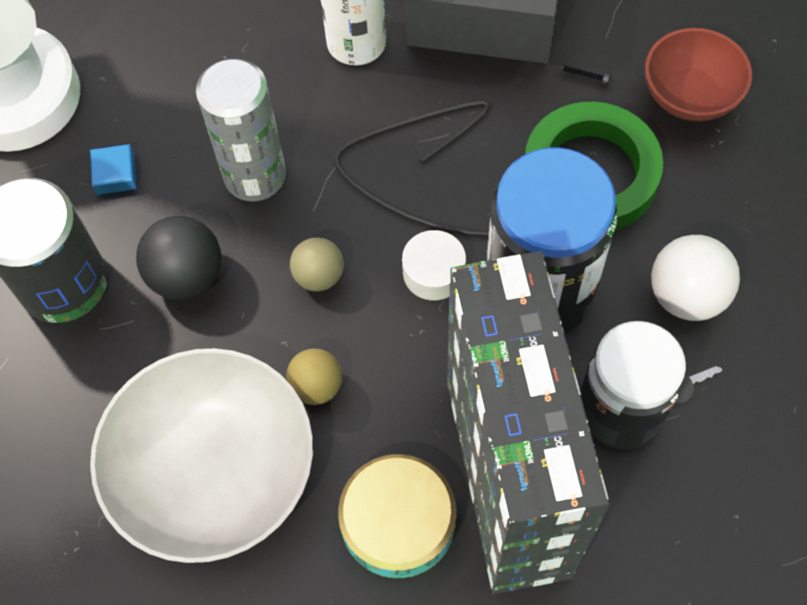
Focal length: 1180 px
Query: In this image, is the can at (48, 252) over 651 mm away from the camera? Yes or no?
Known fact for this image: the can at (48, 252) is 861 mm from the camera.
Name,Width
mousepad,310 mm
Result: Yes.
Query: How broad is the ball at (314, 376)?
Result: 39 mm.
